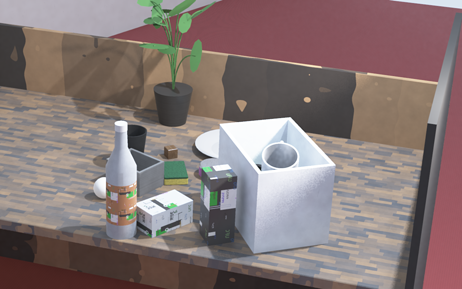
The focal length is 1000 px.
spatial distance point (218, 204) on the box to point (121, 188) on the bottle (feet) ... 0.8
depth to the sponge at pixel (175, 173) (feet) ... 9.2
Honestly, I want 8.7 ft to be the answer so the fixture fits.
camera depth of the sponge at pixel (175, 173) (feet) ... 9.2
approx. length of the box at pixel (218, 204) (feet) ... 0.7
